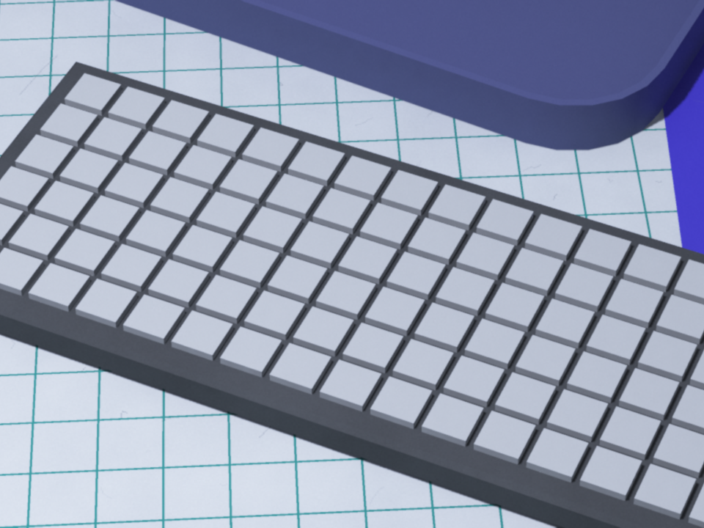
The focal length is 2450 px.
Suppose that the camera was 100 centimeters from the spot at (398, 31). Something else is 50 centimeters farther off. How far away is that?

That comes to 150 centimeters.

